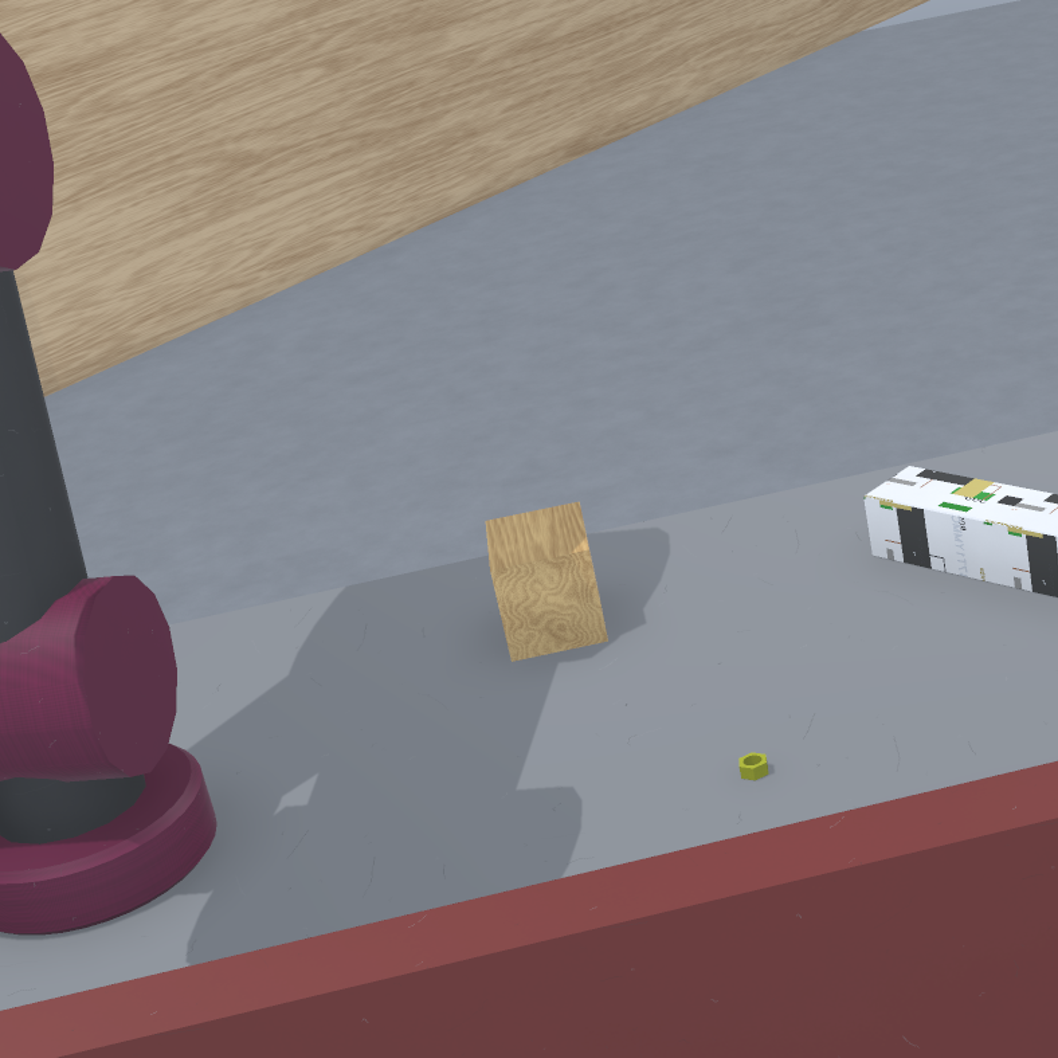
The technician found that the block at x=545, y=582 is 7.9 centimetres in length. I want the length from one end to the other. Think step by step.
Physical span = 7.9 cm (given)
There's nothing to calculate: the length is 7.9 cm.
